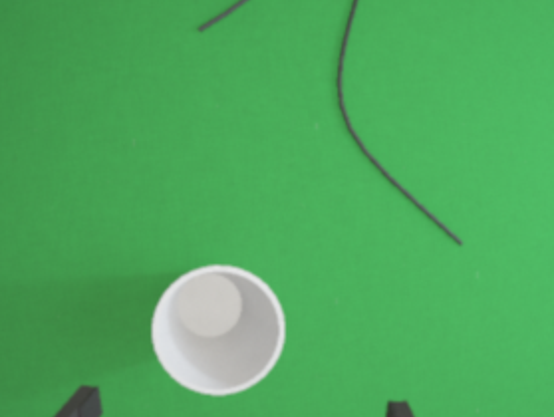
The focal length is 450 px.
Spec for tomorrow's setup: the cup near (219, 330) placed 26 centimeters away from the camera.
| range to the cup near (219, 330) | 37.6 centimeters |
